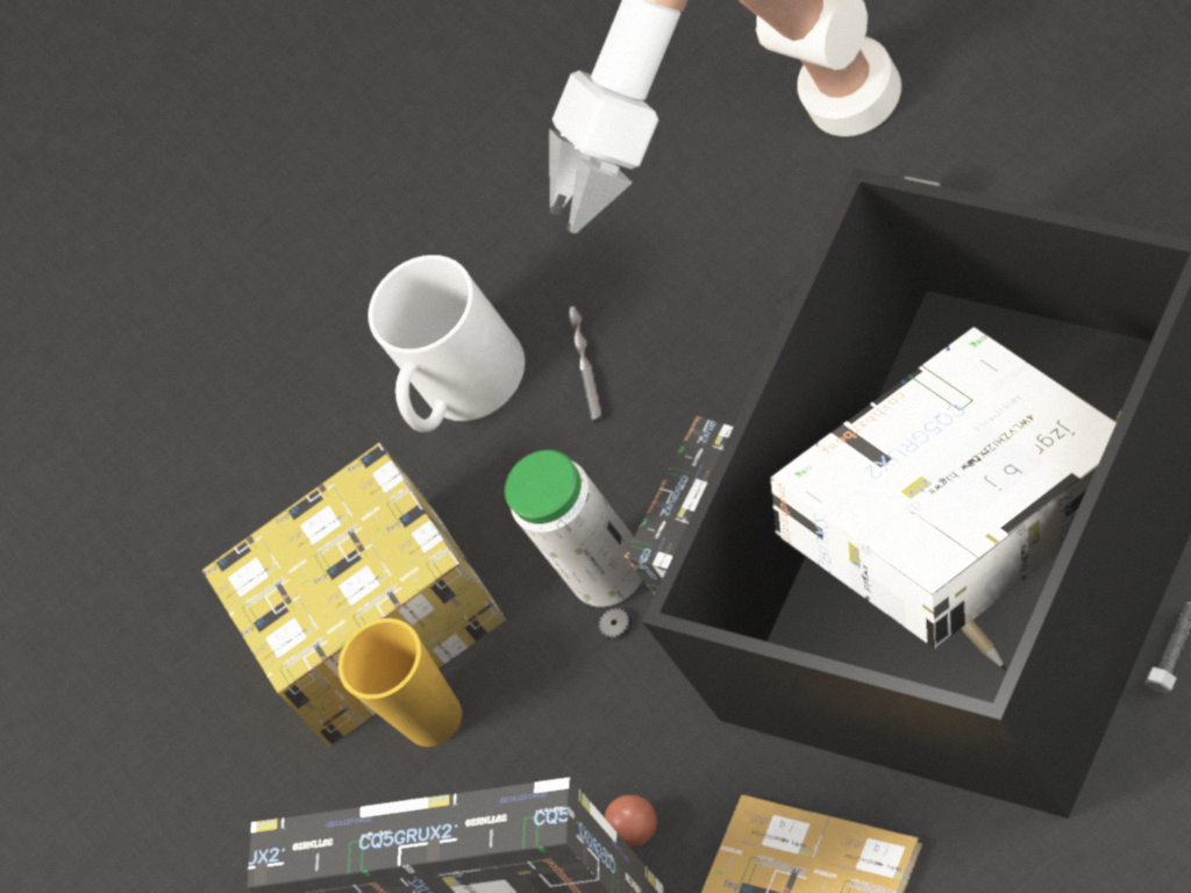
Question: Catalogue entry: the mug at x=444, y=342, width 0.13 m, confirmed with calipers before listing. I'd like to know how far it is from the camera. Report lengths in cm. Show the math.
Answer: Real size ≈ 13.0 cm (from the question)
Edge pixels: (392, 357), (502, 318)
Apparent size = √((502 − 392)² + (357 − 318)²) = 117 px
Focal length ≈ 4970 px
Distance from the camera = focal length × real size ÷ apparent size = 4970 × 13.0 ÷ 117 = 552.2 cm
